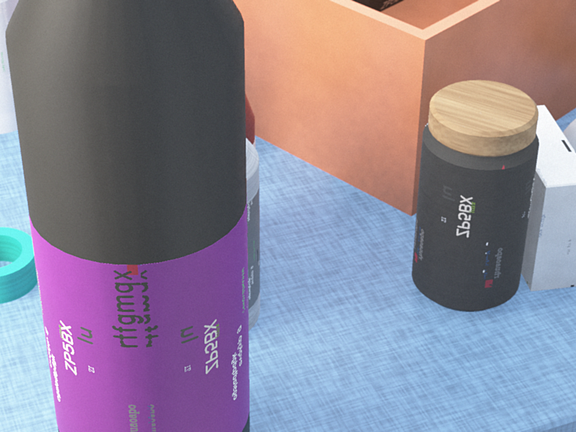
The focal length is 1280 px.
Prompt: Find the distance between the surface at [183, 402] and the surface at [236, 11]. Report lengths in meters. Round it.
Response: Approximately 0.16 meters

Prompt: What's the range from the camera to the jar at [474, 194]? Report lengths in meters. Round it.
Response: Approximately 0.65 meters

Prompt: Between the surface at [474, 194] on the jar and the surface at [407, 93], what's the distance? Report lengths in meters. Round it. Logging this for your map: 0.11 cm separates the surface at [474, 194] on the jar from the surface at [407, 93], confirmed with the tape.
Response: About 0.11 meters, going by the photo. Is 0.11 cm a typo?

